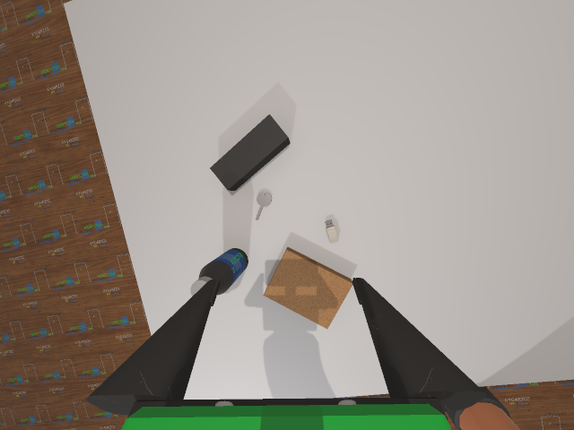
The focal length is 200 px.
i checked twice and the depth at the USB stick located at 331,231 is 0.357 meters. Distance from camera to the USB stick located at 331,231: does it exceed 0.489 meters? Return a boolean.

false

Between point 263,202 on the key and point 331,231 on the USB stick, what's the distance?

roughly 0.135 meters

